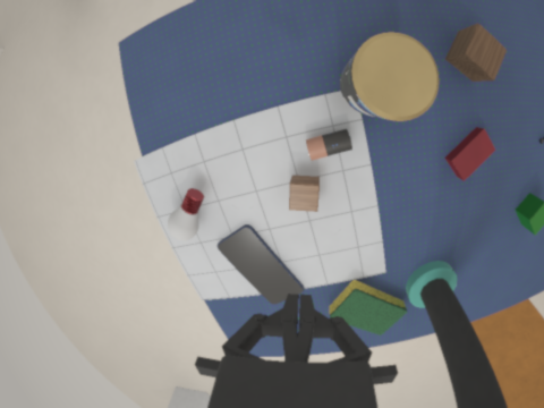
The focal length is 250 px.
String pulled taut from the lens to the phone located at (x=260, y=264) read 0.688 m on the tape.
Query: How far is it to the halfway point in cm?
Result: That would be 34.4 cm.
